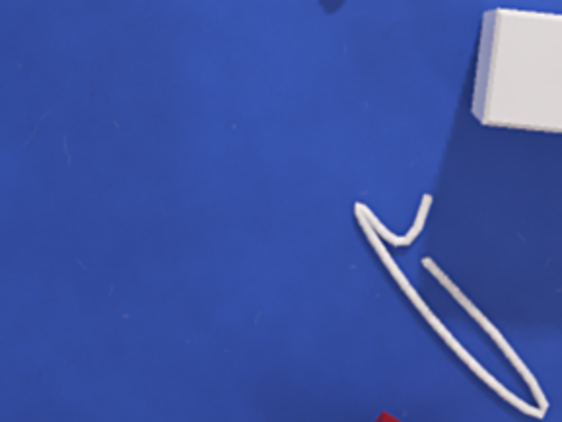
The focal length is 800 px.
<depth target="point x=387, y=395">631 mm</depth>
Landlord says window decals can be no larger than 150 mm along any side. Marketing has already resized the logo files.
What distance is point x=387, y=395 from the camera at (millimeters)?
631 mm.
